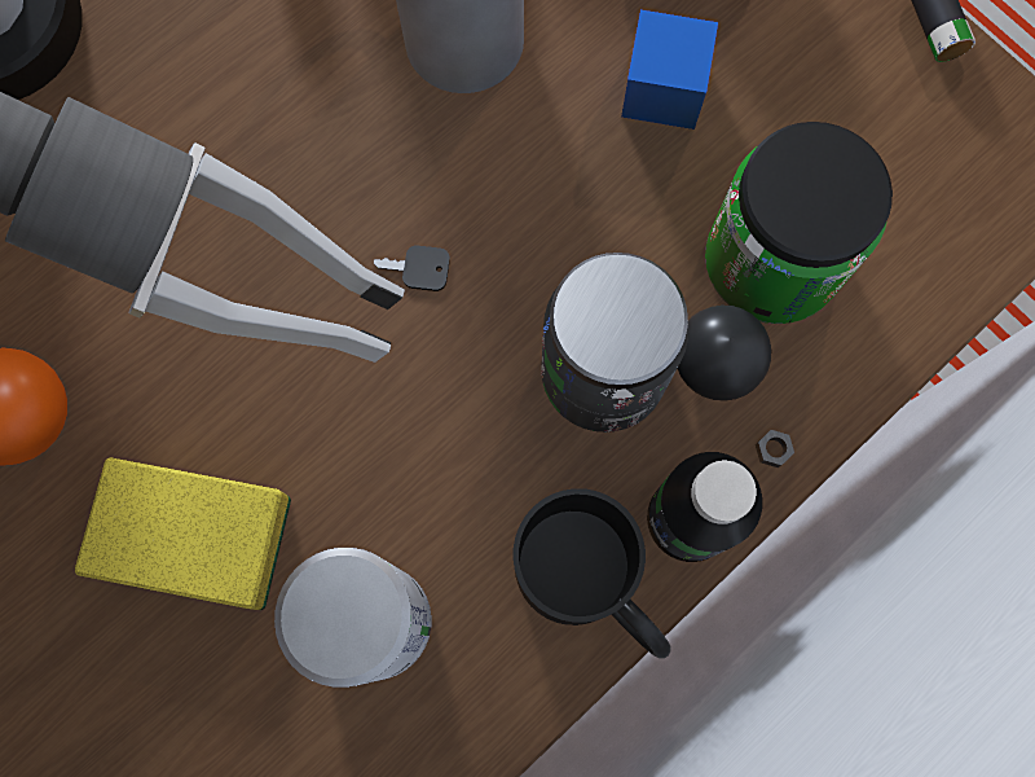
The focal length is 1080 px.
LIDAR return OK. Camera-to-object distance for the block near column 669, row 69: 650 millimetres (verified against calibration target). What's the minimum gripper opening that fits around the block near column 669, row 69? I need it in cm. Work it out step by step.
Distance from the camera = 65.0 cm (as stated)
Endpoints: (631, 63), (708, 76)
Span in pixels = sqrt((708 - 631)^2 + (76 - 63)^2) = 78 px
Real span = distance from the camera * span in pixels / focal length = 65.0 * 78 / 1080 = 4.7 cm
